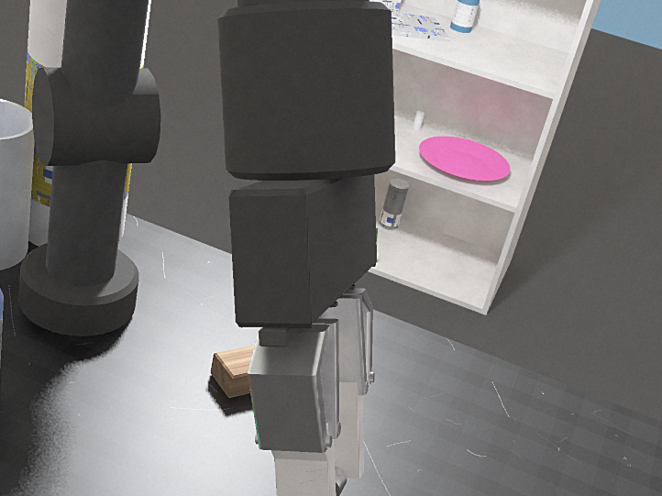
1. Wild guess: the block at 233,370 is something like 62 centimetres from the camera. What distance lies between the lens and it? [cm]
73.2 cm
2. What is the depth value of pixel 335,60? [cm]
37.8 cm
